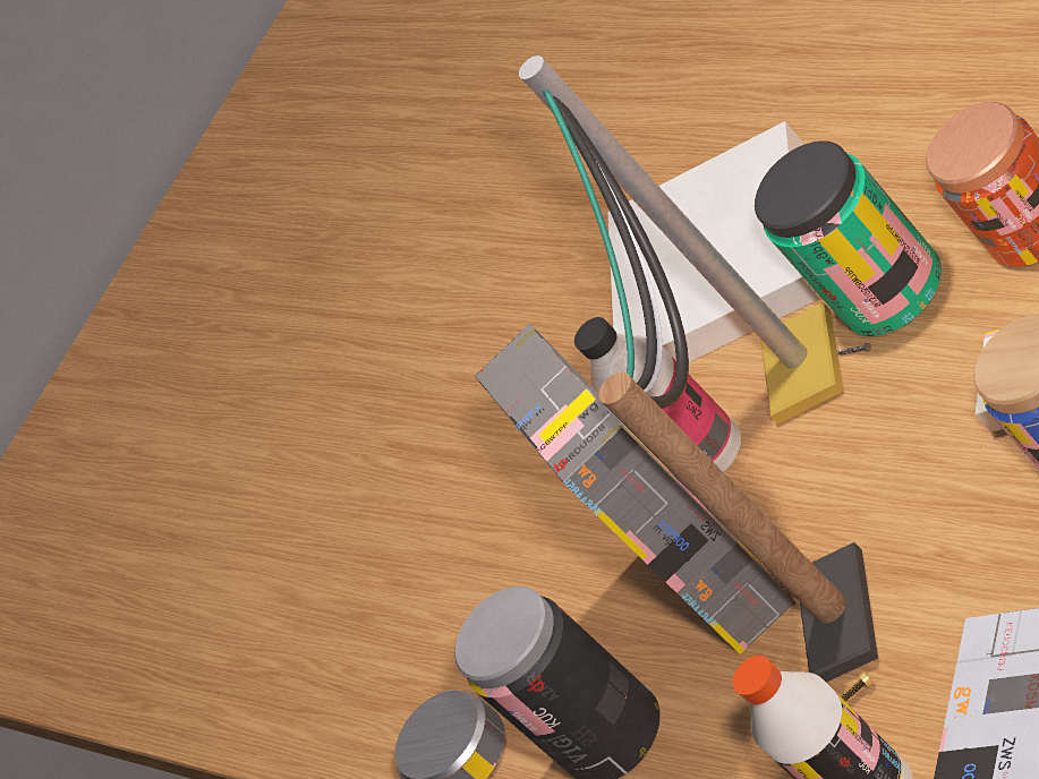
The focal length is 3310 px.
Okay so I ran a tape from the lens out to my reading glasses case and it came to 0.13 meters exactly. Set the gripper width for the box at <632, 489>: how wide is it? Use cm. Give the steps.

Depth ≈ 231.1 cm
Endpoints: (602, 520), (661, 463)
Apparent span = √((661 − 602)² + (520 − 463)²) = 82 px
Real span = depth × apparent span / focal length = 231.1 × 82 / 3310 = 5.7 cm
